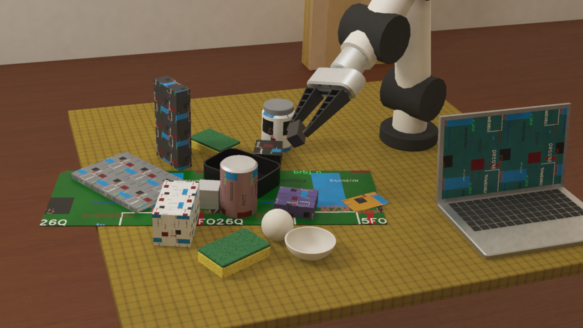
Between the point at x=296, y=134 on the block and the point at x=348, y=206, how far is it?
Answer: roughly 0.19 m
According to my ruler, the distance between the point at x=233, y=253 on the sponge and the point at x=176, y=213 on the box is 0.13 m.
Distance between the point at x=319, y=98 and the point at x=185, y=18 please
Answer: Straight line: 2.78 m.
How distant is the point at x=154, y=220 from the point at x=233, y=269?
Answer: It comes to 0.18 m.
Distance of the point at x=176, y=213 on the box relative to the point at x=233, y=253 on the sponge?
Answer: It comes to 0.13 m.
